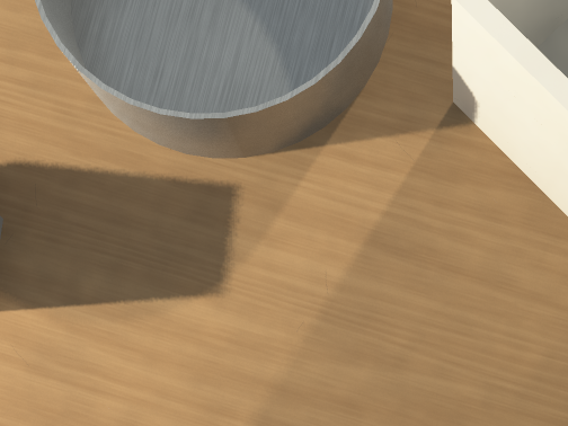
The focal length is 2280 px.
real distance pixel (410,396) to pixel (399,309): 0.05 metres
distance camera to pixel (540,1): 1.22 metres
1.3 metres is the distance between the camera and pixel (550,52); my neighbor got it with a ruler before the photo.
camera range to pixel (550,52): 1.3 metres
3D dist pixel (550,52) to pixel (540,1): 0.1 metres
